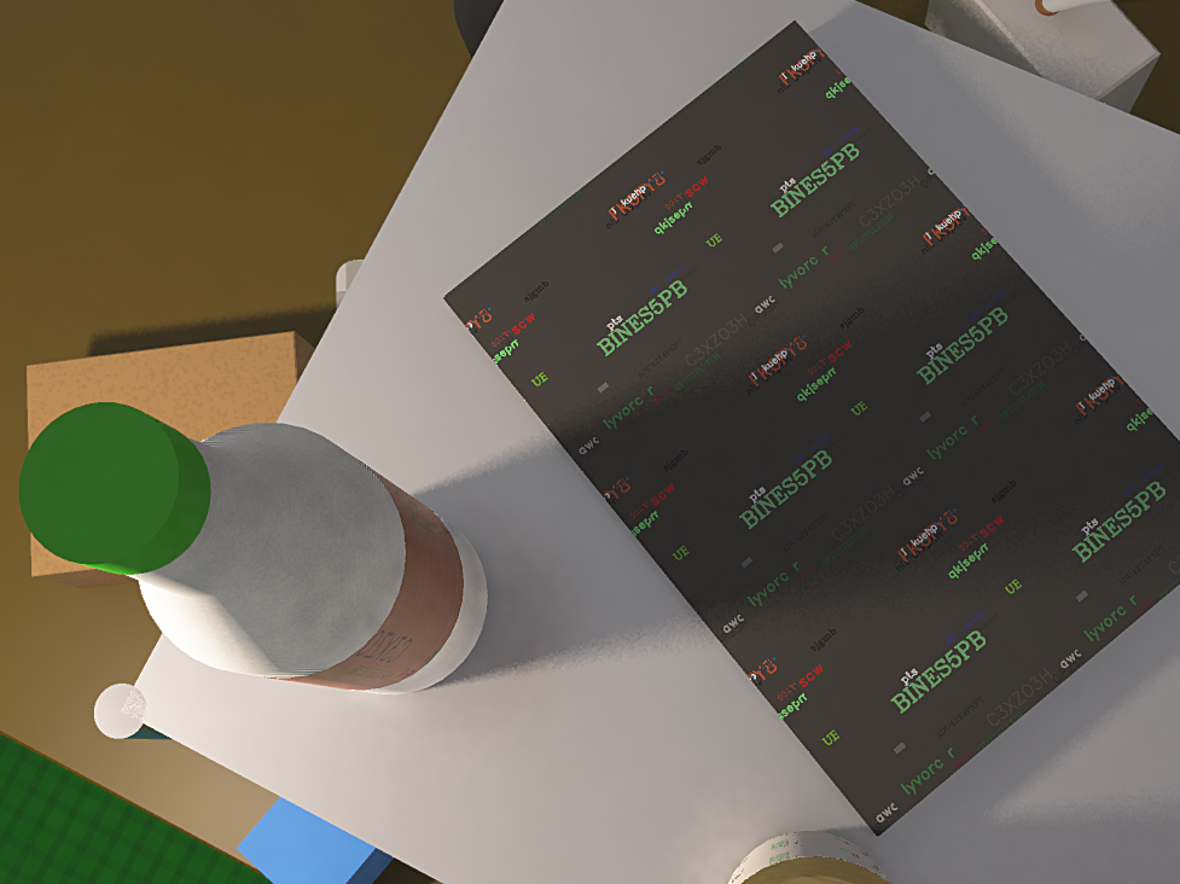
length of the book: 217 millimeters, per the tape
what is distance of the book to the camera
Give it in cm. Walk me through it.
Real size = 21.7 cm (your figure)
Opposite edges: (631, 149), (1064, 679)
Apparent size = sqrt((1064 - 631)^2 + (679 - 149)^2) = 684 px
Focal length ≈ 1630 px
Depth = focal length * real size / apparent size = 1630 * 21.7 / 684 = 51.7 cm
